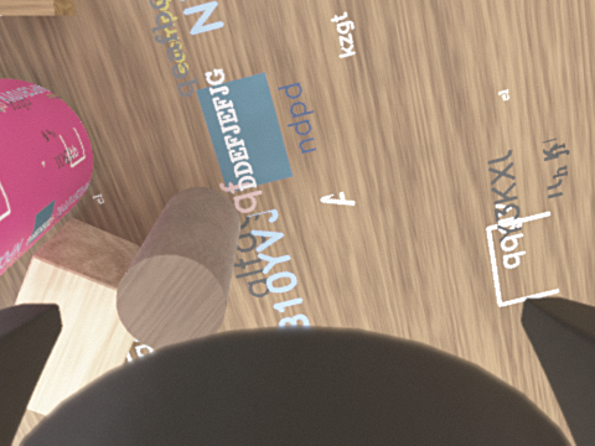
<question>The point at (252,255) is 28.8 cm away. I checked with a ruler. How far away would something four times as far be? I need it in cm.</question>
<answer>115.2 cm</answer>
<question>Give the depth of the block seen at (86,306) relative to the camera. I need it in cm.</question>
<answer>approx. 24.2 cm</answer>
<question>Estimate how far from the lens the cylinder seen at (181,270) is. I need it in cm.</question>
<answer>approx. 19.9 cm</answer>
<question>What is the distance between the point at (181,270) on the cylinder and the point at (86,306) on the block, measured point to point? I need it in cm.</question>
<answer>approx. 6.7 cm</answer>
